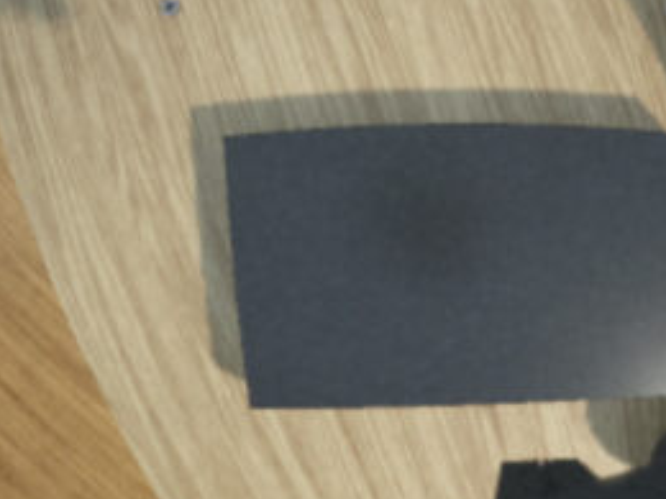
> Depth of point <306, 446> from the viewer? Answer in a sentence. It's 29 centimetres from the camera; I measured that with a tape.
The depth is 29 centimetres.
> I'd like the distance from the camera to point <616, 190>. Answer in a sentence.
It's 23 centimetres away.
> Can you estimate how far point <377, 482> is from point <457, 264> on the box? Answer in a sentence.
It comes to 13 centimetres.
